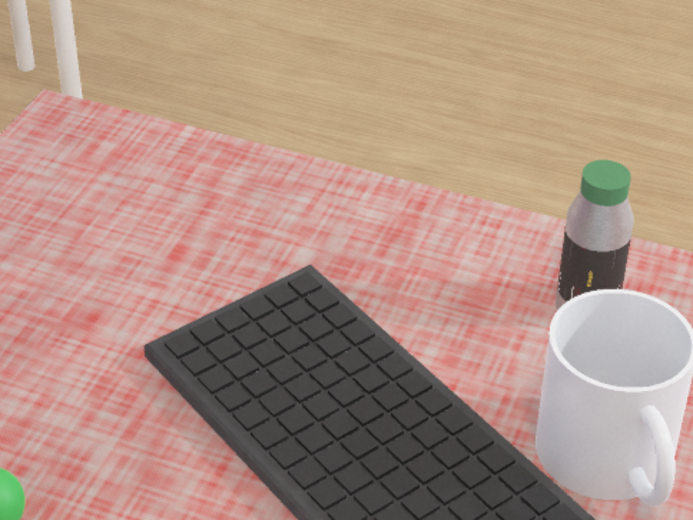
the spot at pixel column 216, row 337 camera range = 985 millimeters
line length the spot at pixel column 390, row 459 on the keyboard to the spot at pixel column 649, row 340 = 169 millimeters
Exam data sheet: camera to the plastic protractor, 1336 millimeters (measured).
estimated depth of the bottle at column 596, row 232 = 968 millimeters
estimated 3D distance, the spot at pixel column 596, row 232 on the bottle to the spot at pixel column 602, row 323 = 70 millimeters
